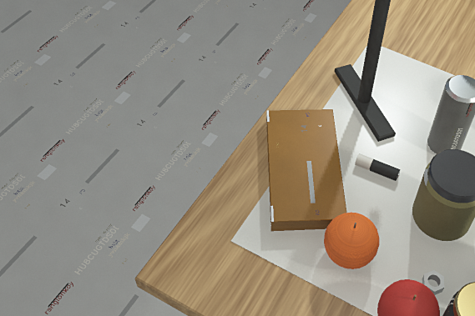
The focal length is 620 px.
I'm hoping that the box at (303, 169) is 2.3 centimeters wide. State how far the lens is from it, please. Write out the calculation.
Actual span ≈ 10.1 cm
Edge pixels: (269, 170), (340, 167)
Span in pixels = √((340 − 269)² + (170 − 167)²) = 71 px
Depth = focal length × actual span / span in pixels = 620 × 10.1 / 71 = 88.2 cm
